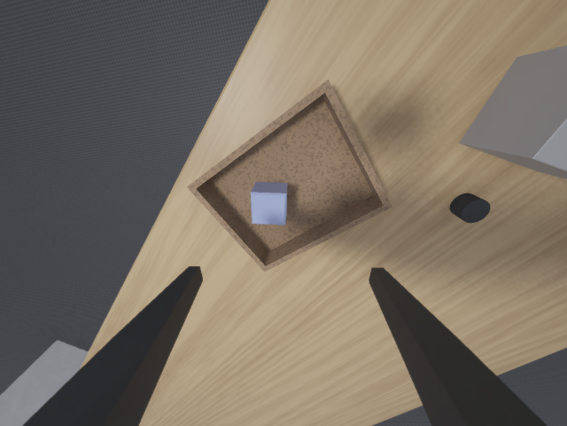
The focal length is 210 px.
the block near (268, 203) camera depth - 165 millimetres.
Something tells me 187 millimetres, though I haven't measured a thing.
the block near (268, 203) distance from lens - 165 millimetres.
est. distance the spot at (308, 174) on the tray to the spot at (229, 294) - 181 millimetres.
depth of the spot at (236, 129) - 171 millimetres.
